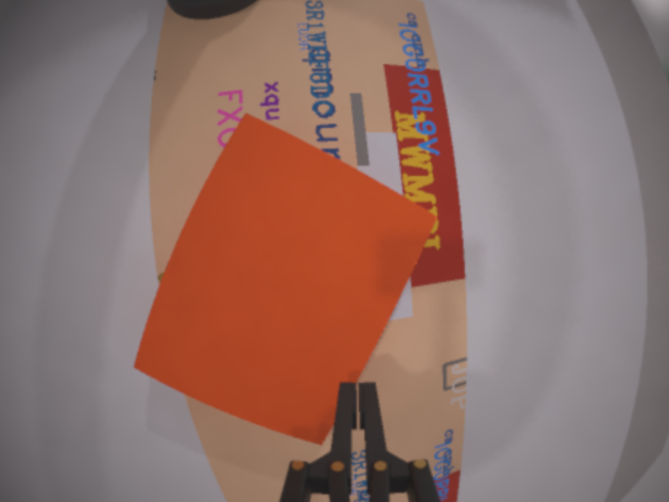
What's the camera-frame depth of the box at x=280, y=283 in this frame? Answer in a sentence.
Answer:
The camera depth at the box at x=280, y=283 is 166 millimeters.
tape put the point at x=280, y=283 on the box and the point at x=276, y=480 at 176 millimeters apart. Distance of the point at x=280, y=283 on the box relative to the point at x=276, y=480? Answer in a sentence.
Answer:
A string stretched from the point at x=280, y=283 on the box to the point at x=276, y=480 would measure 176 millimeters.
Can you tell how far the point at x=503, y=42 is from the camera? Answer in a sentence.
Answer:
The camera depth at the point at x=503, y=42 is 226 millimeters.
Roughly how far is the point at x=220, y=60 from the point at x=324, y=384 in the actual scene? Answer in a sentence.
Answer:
From the point at x=220, y=60 to the point at x=324, y=384 it is 230 millimeters.
